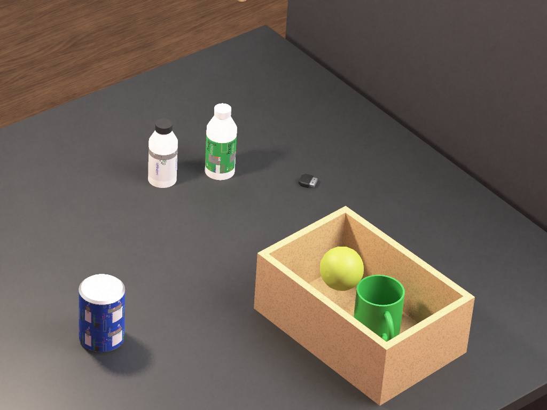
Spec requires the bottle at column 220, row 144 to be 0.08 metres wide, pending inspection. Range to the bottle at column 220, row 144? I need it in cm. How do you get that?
True size ≈ 5.2 cm
Endpoints: (206, 141), (235, 142)
Size in the image = √((235 - 206)² + (142 - 141)²) = 29 px
Focal length ≈ 2060 px
Depth = focal length × true size / size in the image = 2060 × 5.2 / 29 = 369.4 cm
